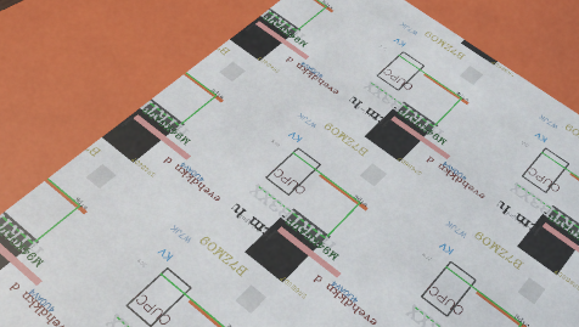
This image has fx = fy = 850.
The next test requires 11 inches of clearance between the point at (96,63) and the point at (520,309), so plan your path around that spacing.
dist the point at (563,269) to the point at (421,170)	3 inches
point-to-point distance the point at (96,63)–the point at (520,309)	8 inches
